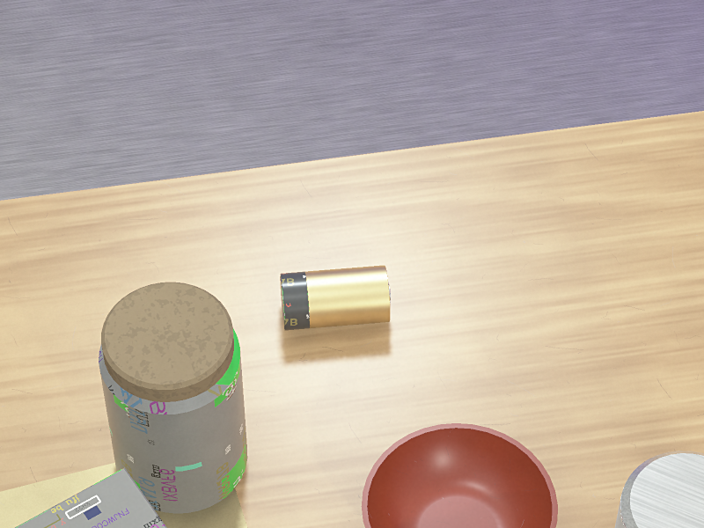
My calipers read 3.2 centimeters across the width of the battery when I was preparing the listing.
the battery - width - 3.2 centimeters.
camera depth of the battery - 119.5 centimeters.
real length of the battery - 6.1 centimeters.
